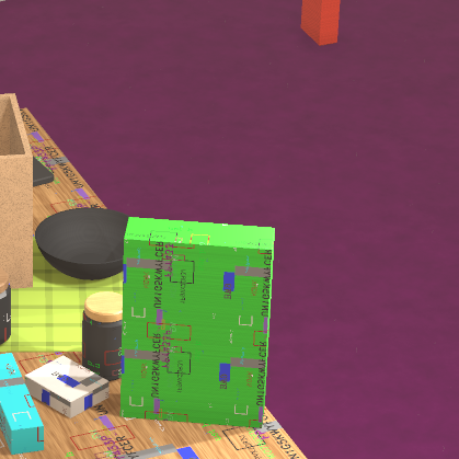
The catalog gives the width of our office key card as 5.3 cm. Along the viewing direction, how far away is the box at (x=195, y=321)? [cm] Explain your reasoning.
Actual size ≈ 19.5 cm
Edge pixels: (123, 318), (268, 326)
Size in pixels = √((268 − 123)² + (326 − 318)²) = 145 px
Focal length ≈ 2590 px
Depth = focal length × actual size ÷ size in pixels = 2590 × 19.5 ÷ 145 = 348.3 cm
